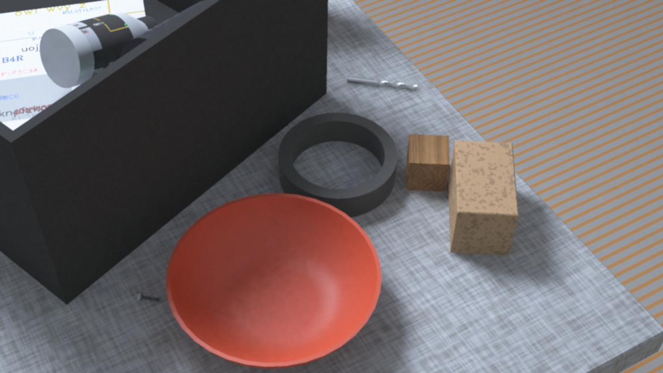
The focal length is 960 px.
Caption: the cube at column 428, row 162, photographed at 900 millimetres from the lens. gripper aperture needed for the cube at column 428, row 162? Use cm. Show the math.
Distance from the camera ≈ 90.0 cm (your figure)
Edge pixels: (406, 161), (449, 163)
Size in the image = √((449 - 406)² + (163 - 161)²) = 43 px
True size = distance from the camera × size in the image / focal length = 90.0 × 43 / 960 = 4.0 cm
